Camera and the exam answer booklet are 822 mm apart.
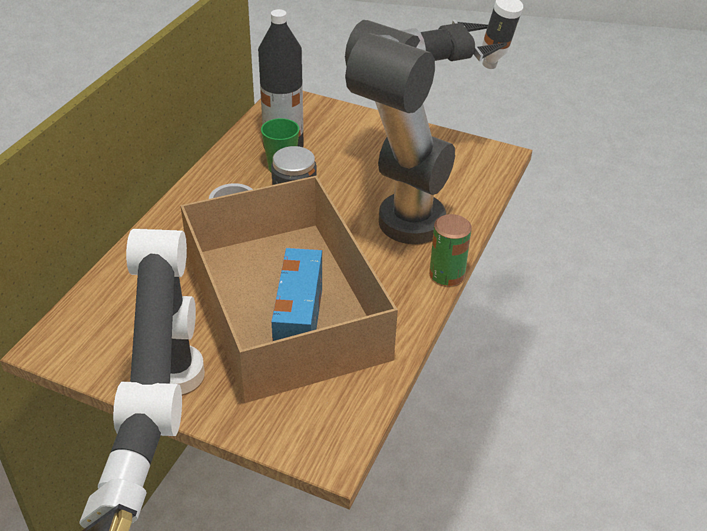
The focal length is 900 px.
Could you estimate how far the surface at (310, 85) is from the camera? The surface at (310, 85) sits about 3886 mm away.
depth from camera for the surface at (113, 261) Roughly 1681 mm.
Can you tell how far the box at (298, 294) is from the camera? It's roughly 1486 mm from the lens.
